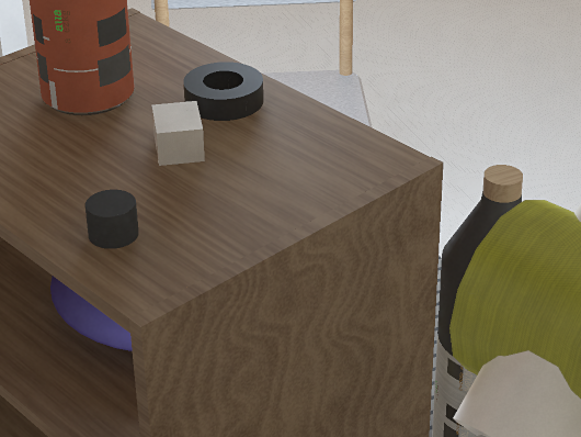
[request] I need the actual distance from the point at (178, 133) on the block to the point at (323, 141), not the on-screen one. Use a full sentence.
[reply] The Euclidean distance from the point at (178, 133) on the block to the point at (323, 141) measures 0.114 m.
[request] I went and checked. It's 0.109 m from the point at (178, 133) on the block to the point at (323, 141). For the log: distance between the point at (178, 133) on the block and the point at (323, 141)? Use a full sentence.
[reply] A string stretched from the point at (178, 133) on the block to the point at (323, 141) would measure 0.109 m.
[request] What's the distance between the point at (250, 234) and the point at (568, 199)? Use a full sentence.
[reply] The distance from the point at (250, 234) to the point at (568, 199) is 2.392 m.
